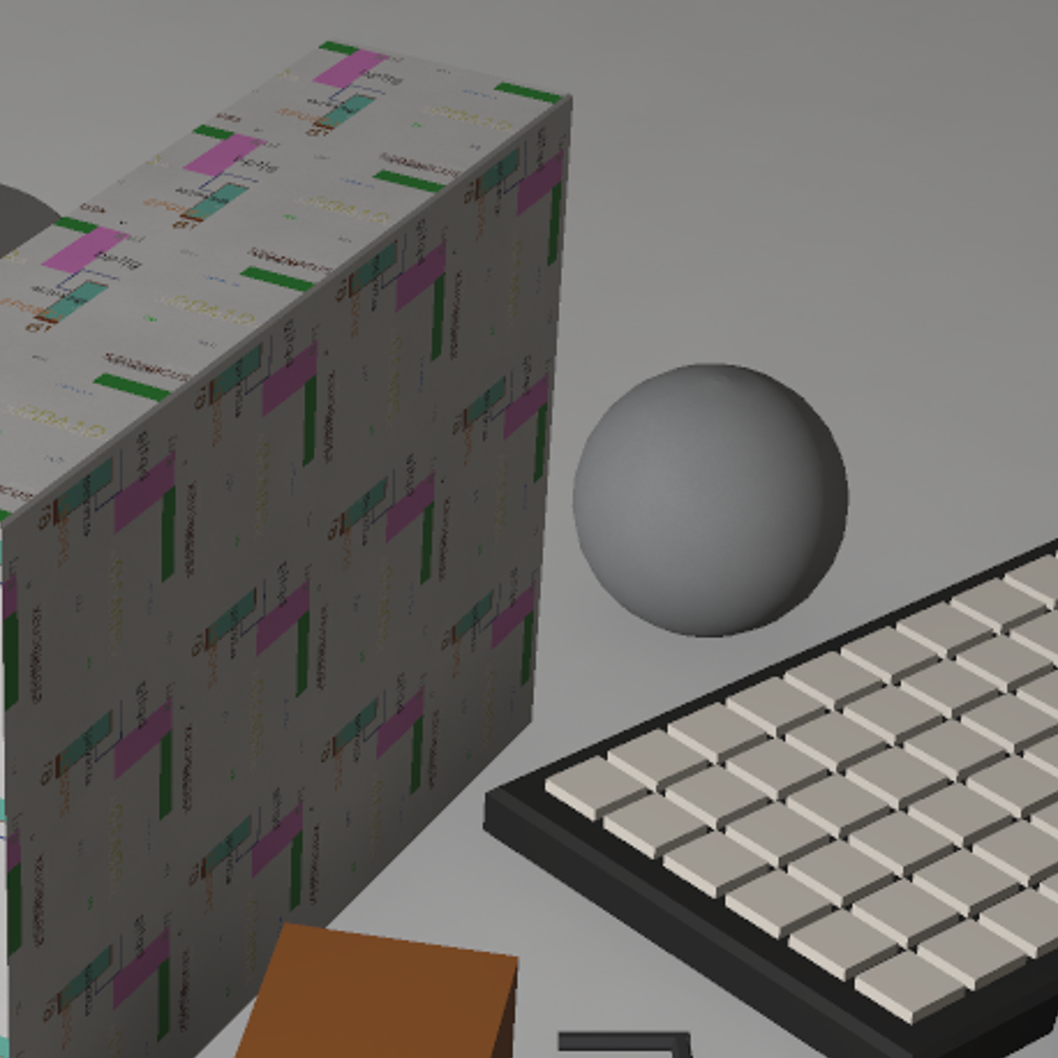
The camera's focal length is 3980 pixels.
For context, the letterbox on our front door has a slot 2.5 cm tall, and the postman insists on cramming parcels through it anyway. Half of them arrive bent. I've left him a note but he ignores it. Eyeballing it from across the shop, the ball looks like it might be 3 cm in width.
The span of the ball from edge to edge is 7 cm.
